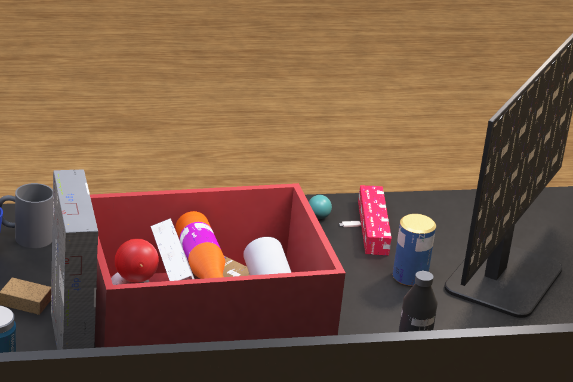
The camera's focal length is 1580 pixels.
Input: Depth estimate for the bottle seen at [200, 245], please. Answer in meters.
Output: 2.7 m.
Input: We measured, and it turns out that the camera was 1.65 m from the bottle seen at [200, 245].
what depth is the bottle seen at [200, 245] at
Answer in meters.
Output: 1.65 m.
